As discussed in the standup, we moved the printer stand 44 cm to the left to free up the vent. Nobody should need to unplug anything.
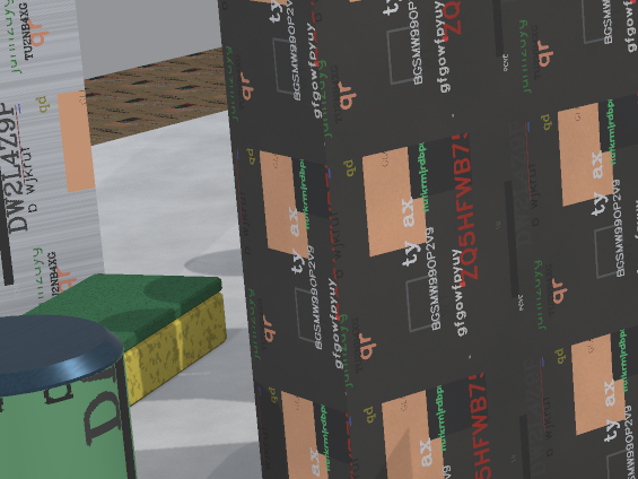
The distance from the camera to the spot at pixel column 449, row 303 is 77.9 cm.
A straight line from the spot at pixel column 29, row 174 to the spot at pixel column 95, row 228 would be 4.1 cm long.
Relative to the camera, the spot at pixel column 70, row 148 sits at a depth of 110.8 cm.
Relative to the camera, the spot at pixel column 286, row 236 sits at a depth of 76.9 cm.
